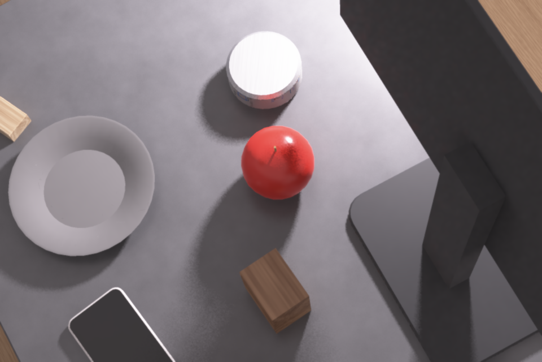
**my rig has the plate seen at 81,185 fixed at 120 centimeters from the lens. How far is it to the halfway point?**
60 centimeters

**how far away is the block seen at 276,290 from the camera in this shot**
108 centimeters

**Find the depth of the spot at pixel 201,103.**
123 centimeters

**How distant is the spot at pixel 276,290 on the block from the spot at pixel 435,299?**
18 centimeters

